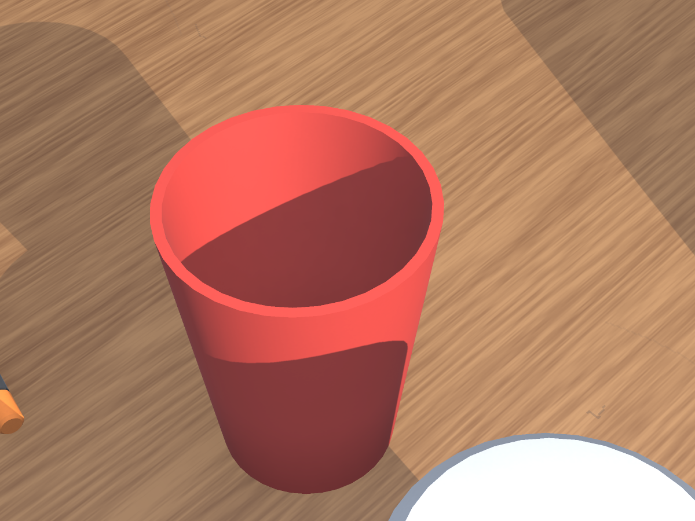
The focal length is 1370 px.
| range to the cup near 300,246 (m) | 0.402 |
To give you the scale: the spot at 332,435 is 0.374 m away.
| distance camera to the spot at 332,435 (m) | 0.374 |
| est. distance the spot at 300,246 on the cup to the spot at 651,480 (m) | 0.155 |
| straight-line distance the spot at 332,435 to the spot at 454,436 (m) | 0.055 |
